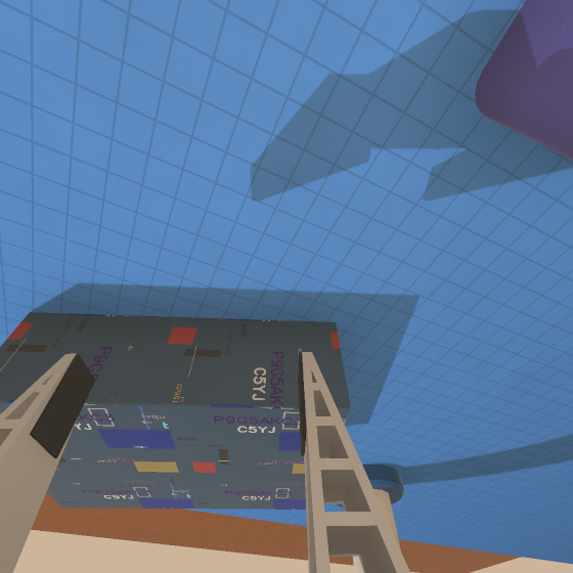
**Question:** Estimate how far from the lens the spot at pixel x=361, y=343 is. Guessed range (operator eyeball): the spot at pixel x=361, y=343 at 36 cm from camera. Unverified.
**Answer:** about 26 cm

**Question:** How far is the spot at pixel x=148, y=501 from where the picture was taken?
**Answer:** about 27.5 cm

